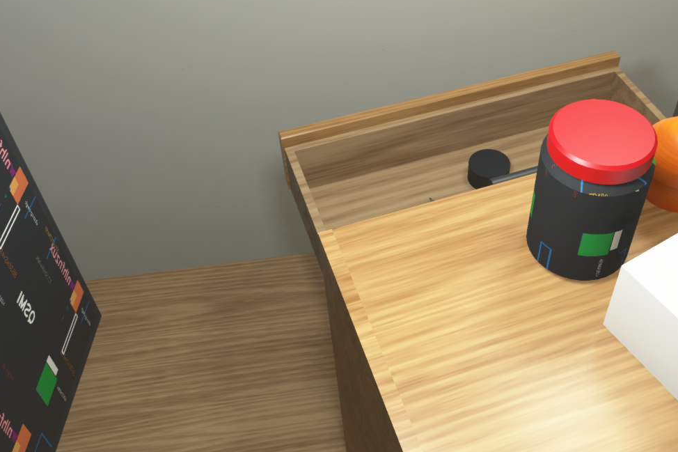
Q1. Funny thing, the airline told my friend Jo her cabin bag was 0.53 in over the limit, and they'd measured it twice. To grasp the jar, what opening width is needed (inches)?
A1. Just about 2.6 in.

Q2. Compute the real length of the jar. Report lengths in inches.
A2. Roughly 4.6 in at its longest.

